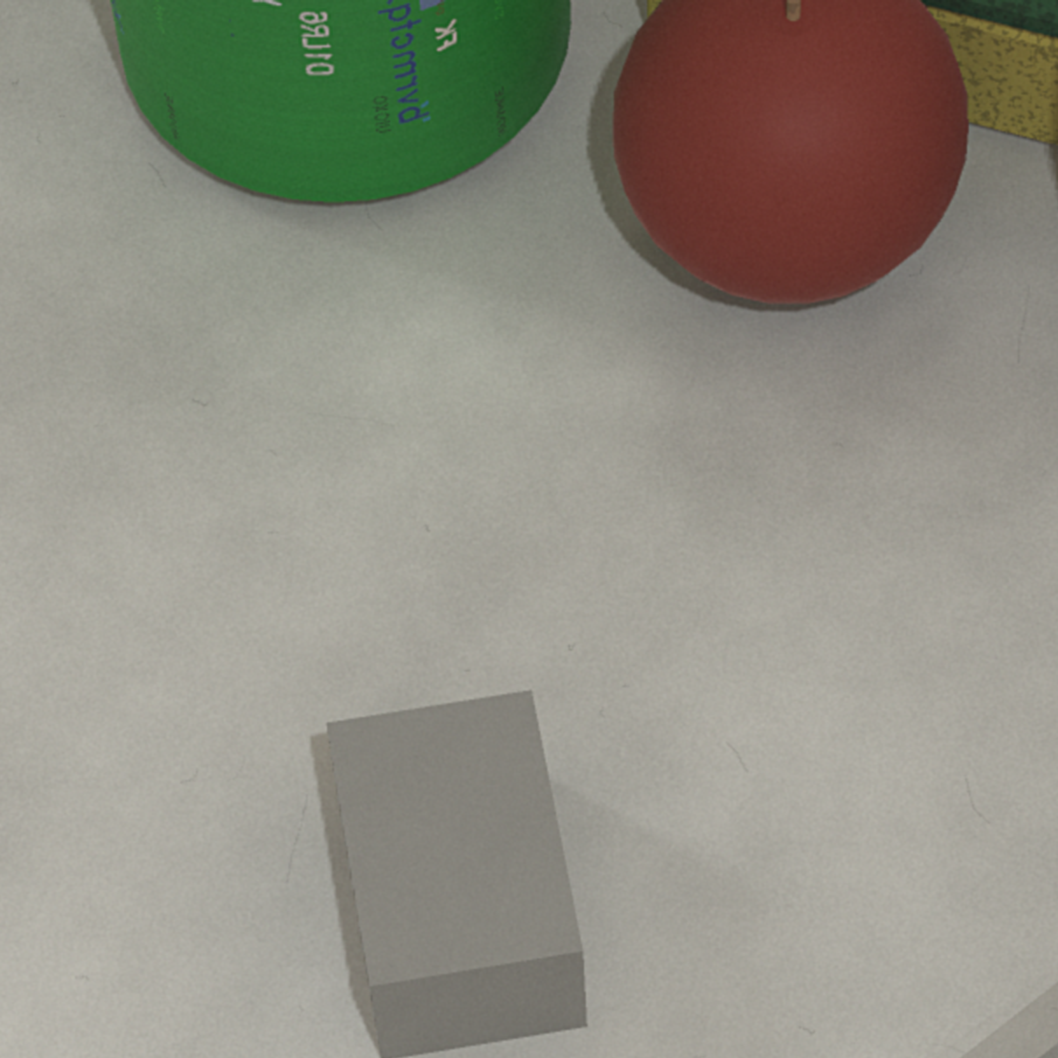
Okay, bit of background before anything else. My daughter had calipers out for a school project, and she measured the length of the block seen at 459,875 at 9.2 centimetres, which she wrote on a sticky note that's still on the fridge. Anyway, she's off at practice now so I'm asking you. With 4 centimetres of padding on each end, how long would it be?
17.2 centimetres

